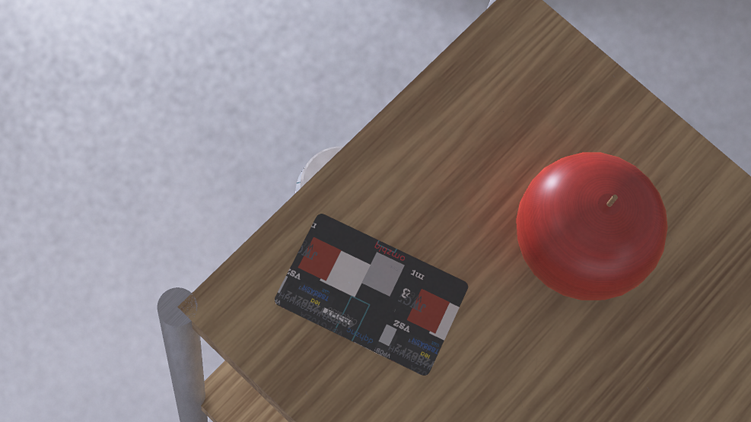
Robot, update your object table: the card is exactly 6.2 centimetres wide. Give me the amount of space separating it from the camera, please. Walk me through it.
Actual size ≈ 6.2 cm (from the question)
Endpoints: (350, 339), (394, 247)
Size in the image = √((394 - 350)² + (339 - 247)²) = 102 px
Focal length ≈ 1340 px
Distance from the camera = focal length × actual size / size in the image = 1340 × 6.2 / 102 = 81.5 cm
